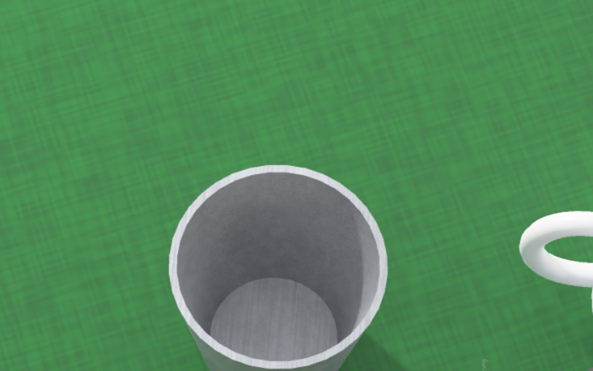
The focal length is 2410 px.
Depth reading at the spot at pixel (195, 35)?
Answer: roughly 1075 mm
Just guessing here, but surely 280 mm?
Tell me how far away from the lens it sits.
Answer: roughly 1075 mm
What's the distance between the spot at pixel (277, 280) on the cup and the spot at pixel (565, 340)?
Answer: roughly 125 mm
